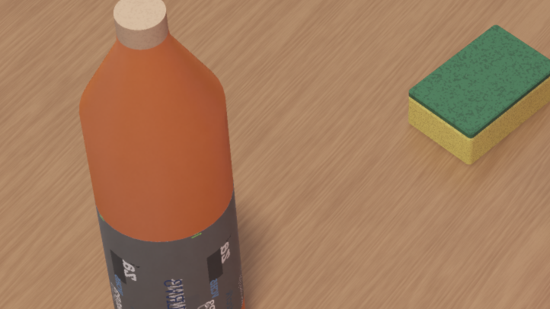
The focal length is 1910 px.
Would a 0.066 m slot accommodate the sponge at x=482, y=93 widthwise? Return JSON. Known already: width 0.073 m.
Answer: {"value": false}
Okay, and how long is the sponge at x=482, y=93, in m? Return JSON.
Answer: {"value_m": 0.107}
